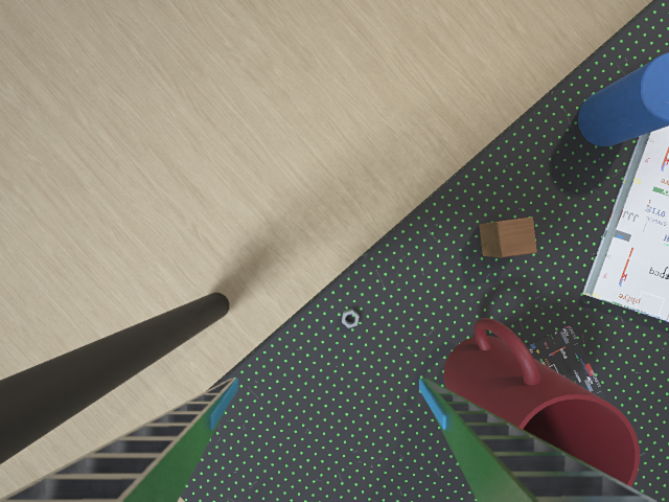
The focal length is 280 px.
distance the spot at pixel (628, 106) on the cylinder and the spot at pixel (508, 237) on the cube 14.2 centimeters.
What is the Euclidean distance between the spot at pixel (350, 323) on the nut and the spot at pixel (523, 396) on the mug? 14.8 centimeters.
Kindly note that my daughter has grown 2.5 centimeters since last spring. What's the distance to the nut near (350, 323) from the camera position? 28.2 centimeters.
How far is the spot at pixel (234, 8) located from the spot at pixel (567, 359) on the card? 122.9 centimeters.
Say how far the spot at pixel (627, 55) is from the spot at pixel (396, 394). 41.4 centimeters.
